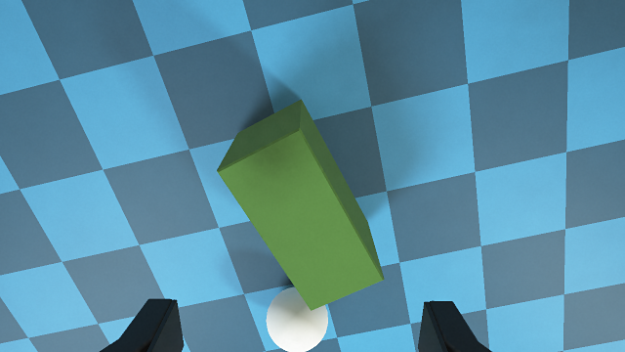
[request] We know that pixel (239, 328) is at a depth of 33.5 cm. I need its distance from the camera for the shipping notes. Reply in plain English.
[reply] Along the camera's viewing axis, pixel (239, 328) is 33.5 cm out.
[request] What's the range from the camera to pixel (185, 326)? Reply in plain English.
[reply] Measured from the camera, pixel (185, 326) is 33.3 cm away.
